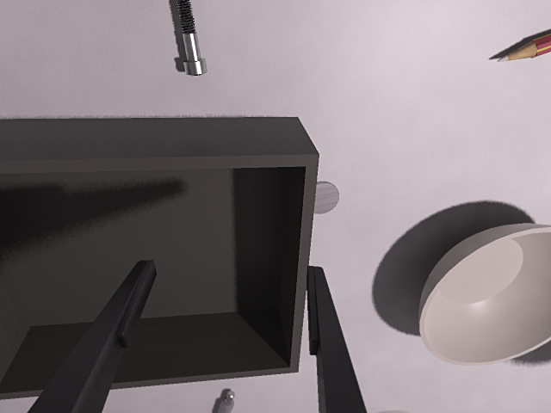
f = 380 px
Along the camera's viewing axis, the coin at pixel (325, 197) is 206 millimetres out.
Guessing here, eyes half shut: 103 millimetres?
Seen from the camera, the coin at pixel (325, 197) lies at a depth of 206 millimetres.
